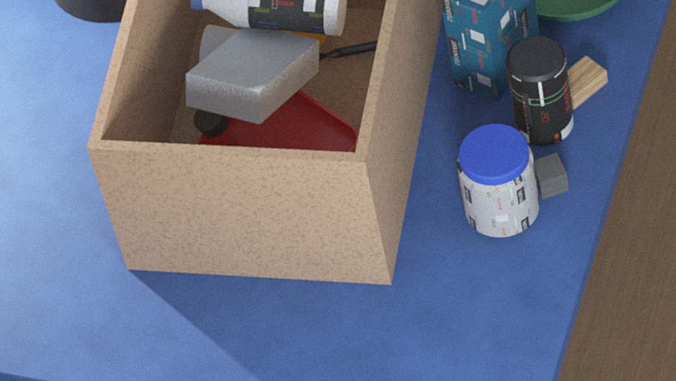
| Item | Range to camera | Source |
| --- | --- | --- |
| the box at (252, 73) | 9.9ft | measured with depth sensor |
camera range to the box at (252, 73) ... 9.9ft
